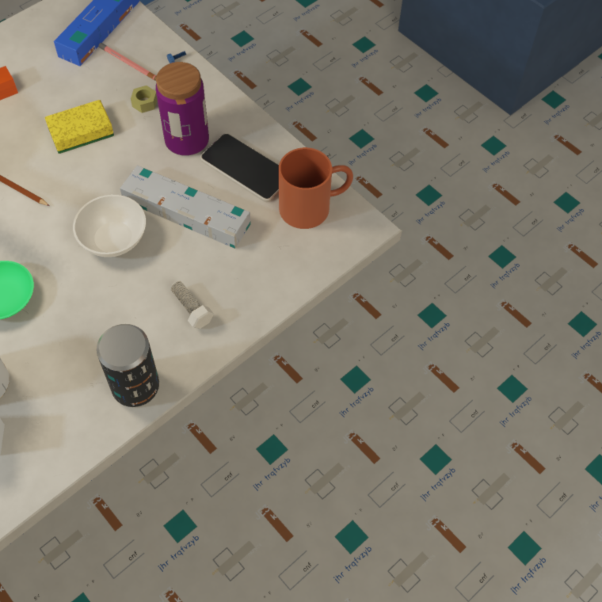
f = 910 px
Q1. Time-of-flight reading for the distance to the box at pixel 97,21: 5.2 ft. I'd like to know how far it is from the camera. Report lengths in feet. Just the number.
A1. 5.2

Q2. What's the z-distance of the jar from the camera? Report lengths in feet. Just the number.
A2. 4.5

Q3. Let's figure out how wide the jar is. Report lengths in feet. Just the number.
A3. 0.2

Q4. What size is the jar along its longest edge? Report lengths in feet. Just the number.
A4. 0.5

